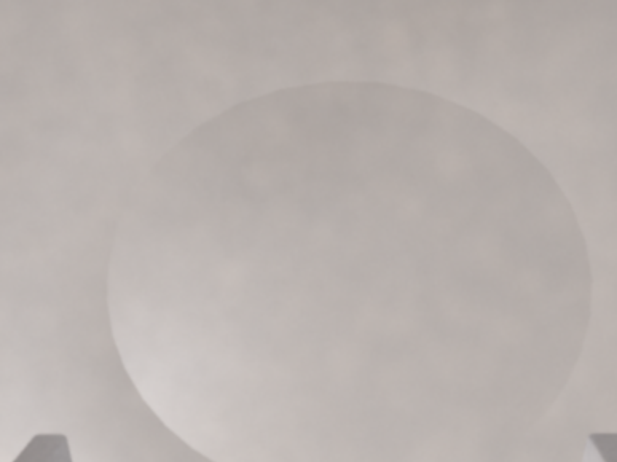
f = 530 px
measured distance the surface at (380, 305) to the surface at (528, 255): 4.6 cm
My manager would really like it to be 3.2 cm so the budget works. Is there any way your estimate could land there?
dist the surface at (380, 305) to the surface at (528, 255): 4.6 cm
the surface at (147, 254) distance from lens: 16.1 cm
